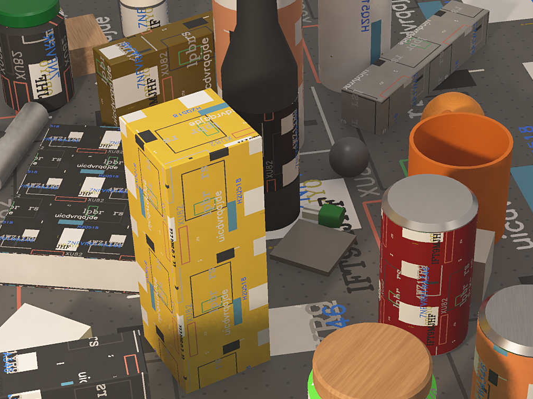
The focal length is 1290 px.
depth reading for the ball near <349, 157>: 109.4cm
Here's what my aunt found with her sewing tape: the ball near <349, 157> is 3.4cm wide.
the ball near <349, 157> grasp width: 3.4cm
